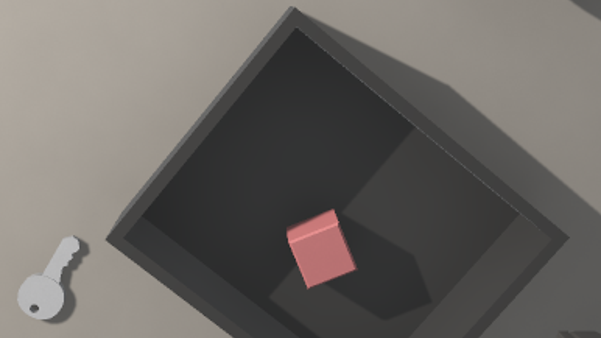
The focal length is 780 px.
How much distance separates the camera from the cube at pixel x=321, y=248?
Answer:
Around 12.6 inches.
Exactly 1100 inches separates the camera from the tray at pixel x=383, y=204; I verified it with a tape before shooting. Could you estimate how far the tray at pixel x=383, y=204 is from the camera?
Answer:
Roughly 13.4 inches. The 1100 inches figure must have the wrong number or unit.
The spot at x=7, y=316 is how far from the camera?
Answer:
Around 13.6 inches.
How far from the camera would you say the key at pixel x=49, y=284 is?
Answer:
Around 13.4 inches.
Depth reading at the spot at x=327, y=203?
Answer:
Around 13.4 inches.
